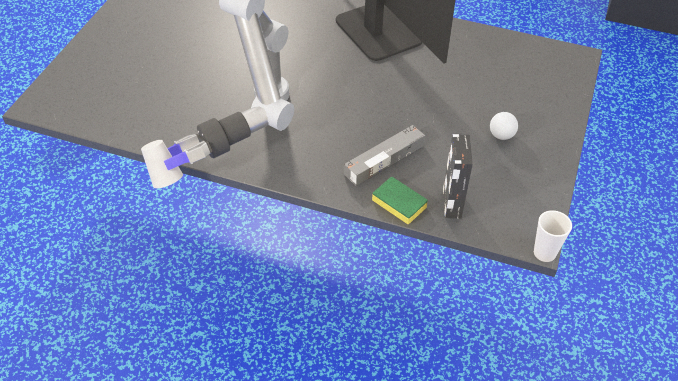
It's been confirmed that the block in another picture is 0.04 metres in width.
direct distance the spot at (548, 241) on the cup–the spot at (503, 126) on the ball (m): 0.36
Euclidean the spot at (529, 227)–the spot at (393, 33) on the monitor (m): 0.72
